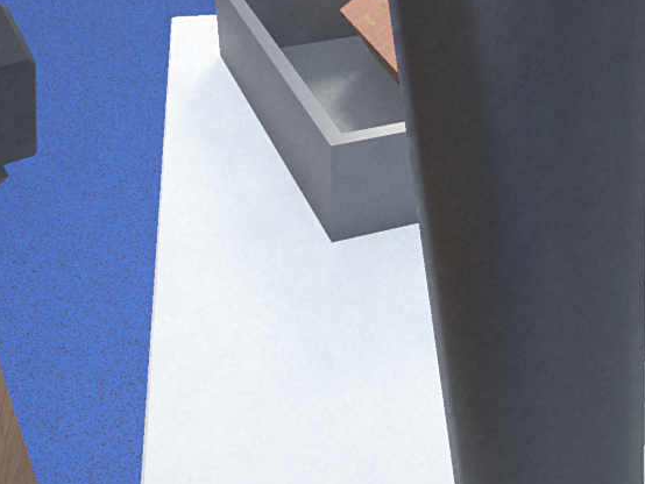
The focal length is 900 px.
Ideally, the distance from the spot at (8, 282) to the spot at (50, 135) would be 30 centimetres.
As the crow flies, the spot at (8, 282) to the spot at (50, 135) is 64 centimetres.
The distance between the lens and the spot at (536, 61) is 15 centimetres.
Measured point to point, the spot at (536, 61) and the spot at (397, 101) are 59 centimetres apart.
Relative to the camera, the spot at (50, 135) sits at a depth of 253 centimetres.
